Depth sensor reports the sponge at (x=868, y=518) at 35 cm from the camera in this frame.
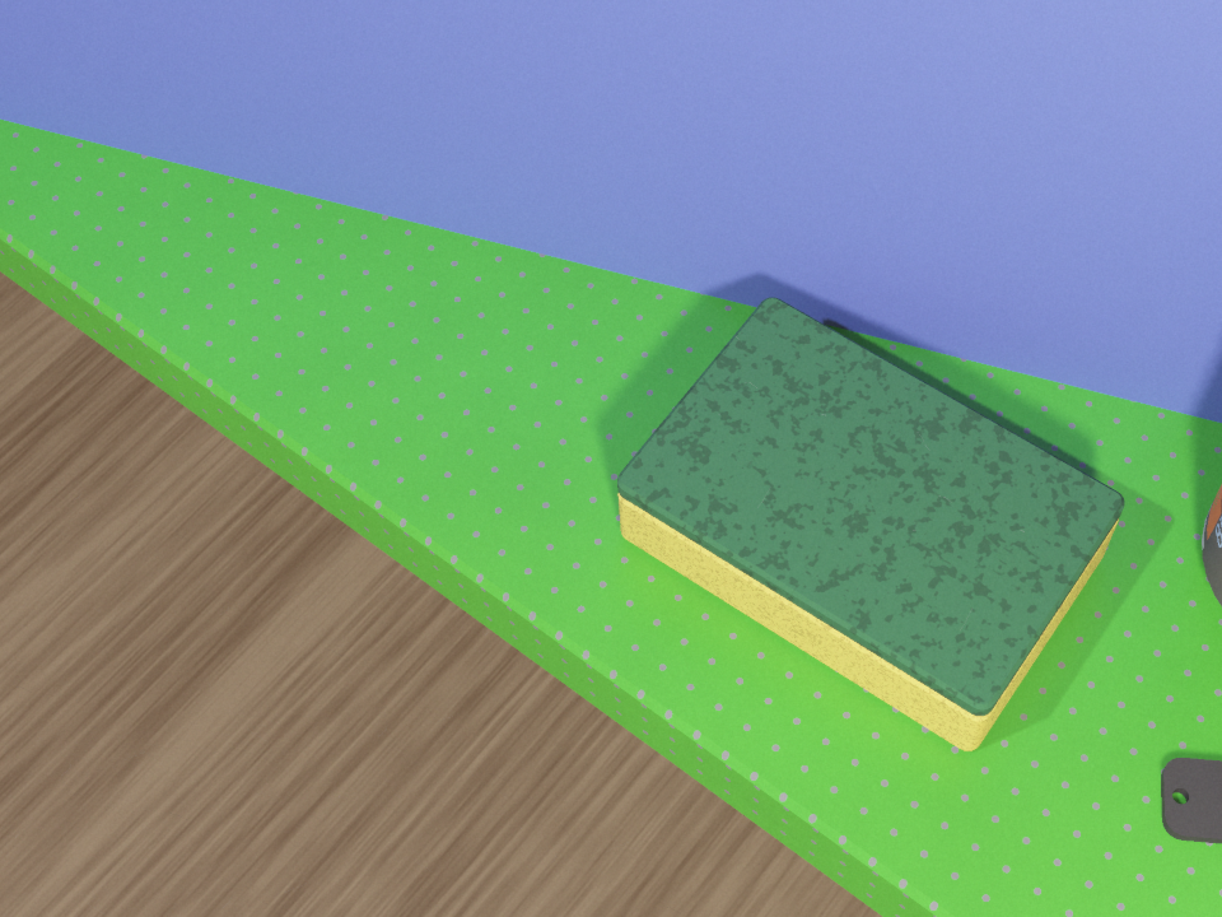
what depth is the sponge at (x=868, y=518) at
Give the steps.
Depth = 35.0 cm (your figure)
There's nothing to calculate: the depth is 35.0 cm.
